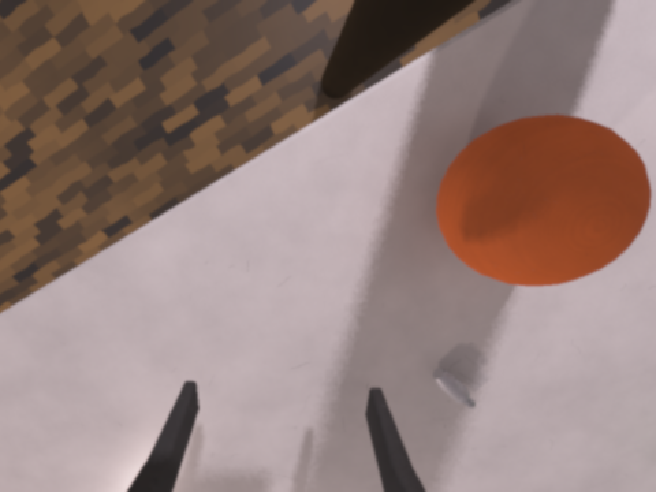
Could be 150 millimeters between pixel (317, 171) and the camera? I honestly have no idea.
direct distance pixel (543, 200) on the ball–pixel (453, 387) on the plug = 135 millimeters.
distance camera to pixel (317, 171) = 162 millimeters.
